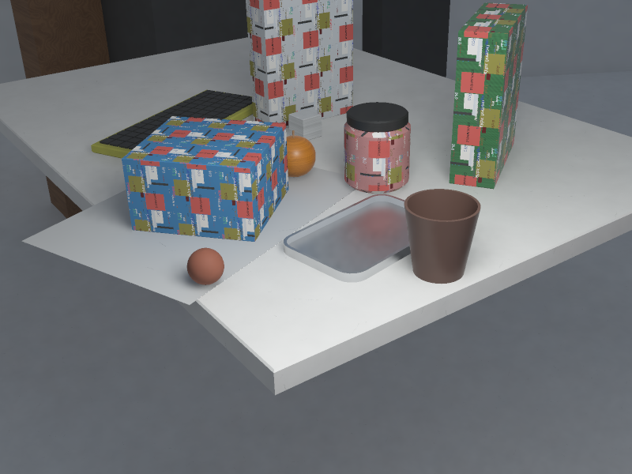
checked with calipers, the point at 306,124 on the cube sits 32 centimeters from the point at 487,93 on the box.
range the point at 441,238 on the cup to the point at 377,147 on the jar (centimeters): 24
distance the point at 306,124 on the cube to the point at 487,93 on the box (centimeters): 32
